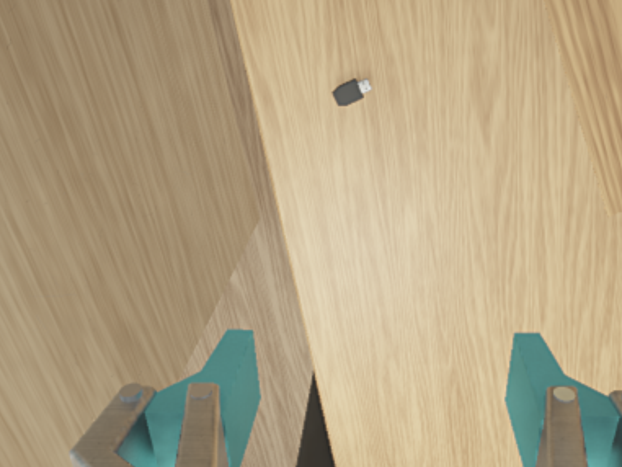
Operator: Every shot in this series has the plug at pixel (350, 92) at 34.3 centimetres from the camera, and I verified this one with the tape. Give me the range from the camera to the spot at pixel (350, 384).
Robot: The camera is 43.9 centimetres from the spot at pixel (350, 384).
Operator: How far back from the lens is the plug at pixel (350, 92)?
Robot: The depth is 34.3 centimetres.
